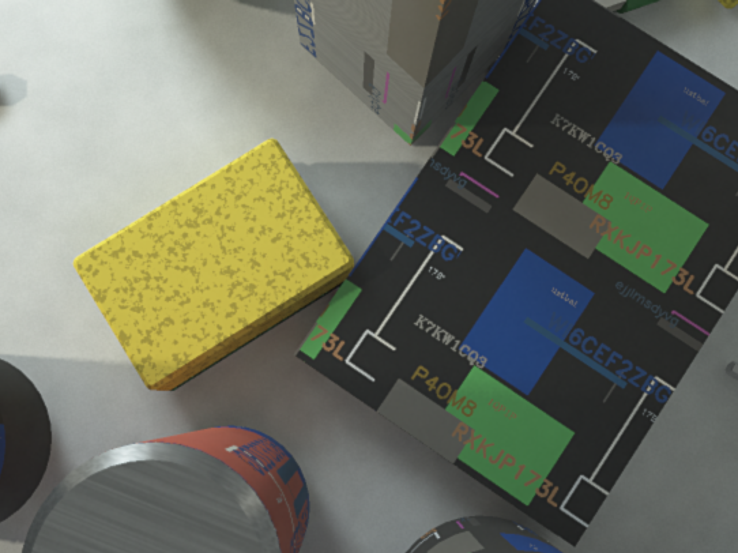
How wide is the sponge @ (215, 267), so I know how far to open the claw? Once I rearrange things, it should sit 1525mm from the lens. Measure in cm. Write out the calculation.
Distance ~ 27.5 cm
Edges: (173, 197), (258, 335)
Size in the image = sqrt((258 - 173)**2 + (335 - 197)**2) = 162 px
Focal length ~ 700 px
True size = distance * size in the image / focal length = 27.5 * 162 / 700 = 6.4 cm
